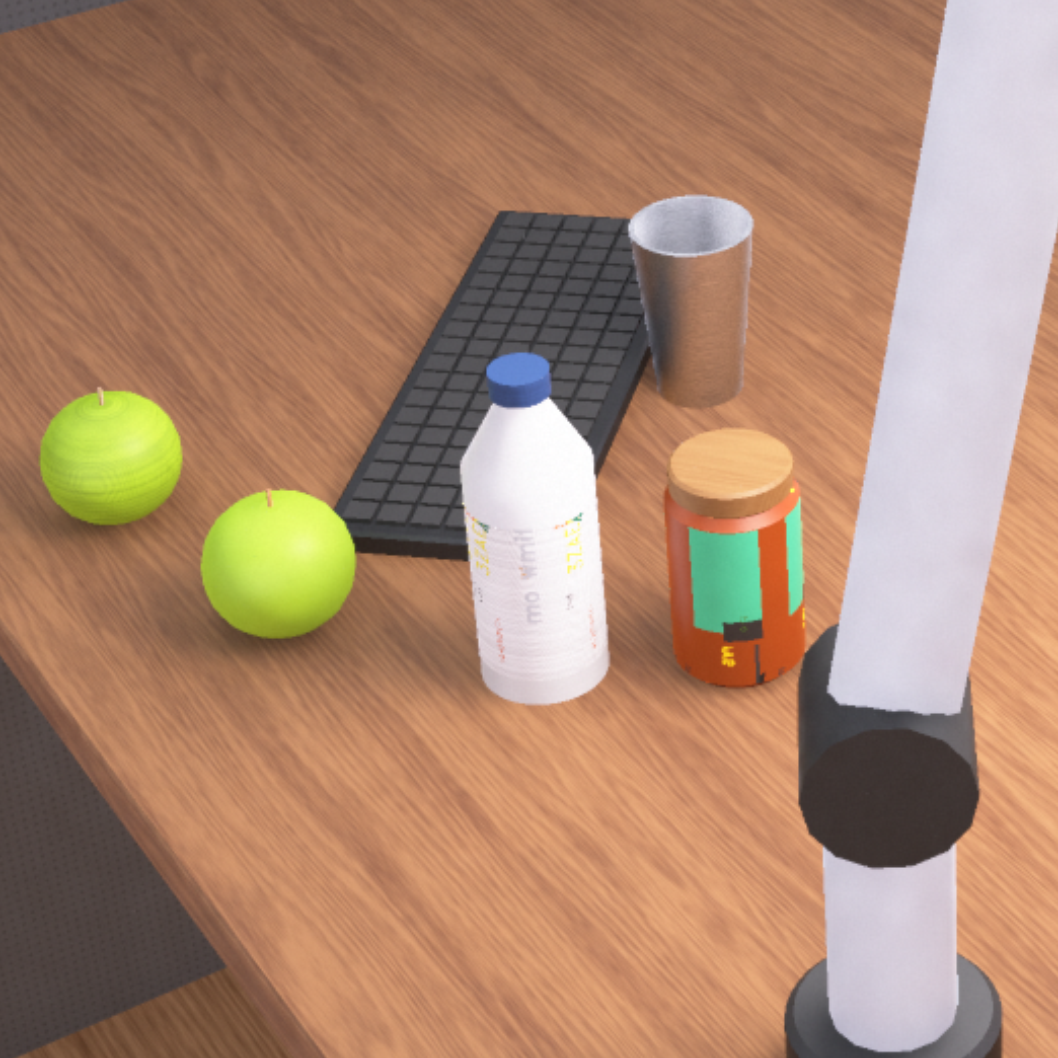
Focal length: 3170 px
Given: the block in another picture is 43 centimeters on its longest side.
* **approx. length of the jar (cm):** 13
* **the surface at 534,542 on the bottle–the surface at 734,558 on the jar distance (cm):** 10
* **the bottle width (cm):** 6
